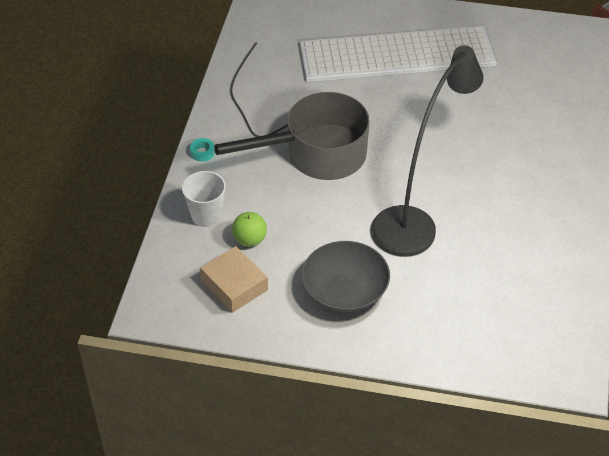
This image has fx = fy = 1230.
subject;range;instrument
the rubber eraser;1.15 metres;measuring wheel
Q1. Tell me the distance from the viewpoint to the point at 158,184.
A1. I'd say 3.82 metres.

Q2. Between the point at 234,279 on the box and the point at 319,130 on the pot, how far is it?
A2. Just about 0.47 metres.

